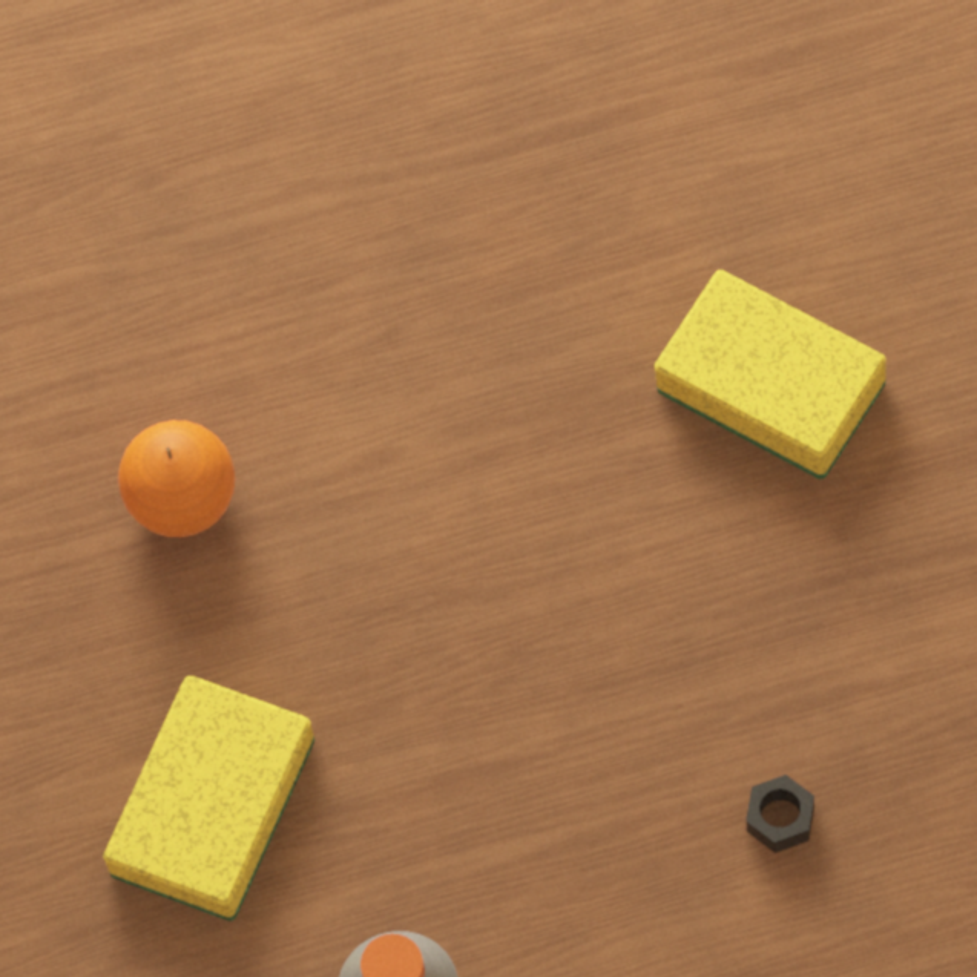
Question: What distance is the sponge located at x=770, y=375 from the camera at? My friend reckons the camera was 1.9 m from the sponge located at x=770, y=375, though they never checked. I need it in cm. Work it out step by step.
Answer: Actual span ≈ 7.1 cm
Edges: (738, 434), (802, 314)
Span in the image = √((802 - 738)² + (434 - 314)²) = 136 px
Focal length ≈ 5660 px
Distance from the camera = focal length · actual span / span in the image = 5660 · 7.1 / 136 = 295.5 cm
